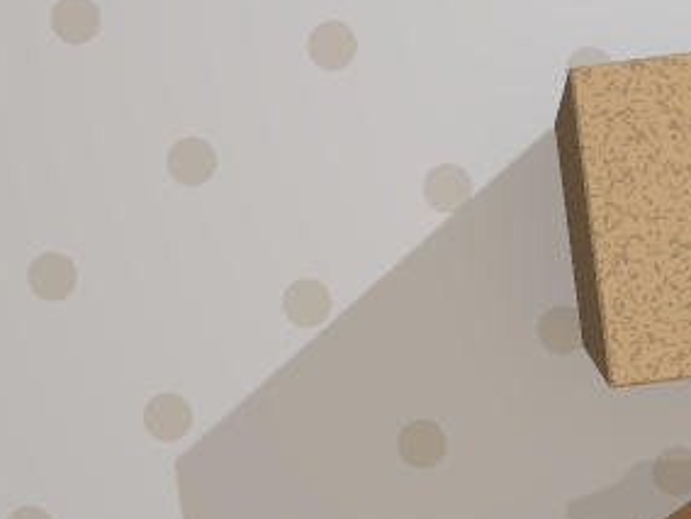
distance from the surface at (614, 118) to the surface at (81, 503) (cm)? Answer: around 20 centimeters
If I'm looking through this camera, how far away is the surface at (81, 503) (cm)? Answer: around 28 centimeters
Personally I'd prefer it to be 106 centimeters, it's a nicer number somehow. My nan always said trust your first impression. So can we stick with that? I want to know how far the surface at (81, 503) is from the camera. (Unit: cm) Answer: around 28 centimeters
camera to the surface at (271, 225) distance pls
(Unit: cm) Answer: around 27 centimeters
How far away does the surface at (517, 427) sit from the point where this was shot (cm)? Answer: around 25 centimeters
